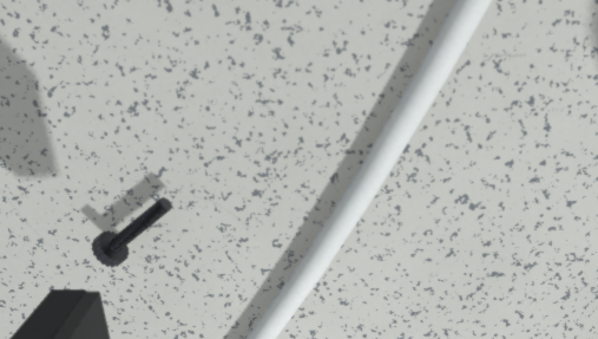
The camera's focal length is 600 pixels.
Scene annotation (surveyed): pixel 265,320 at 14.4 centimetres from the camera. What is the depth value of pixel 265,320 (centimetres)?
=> 14.4
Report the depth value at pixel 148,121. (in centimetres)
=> 12.8
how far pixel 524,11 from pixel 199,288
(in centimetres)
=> 9.5
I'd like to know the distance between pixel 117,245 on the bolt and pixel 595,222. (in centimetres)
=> 10.5
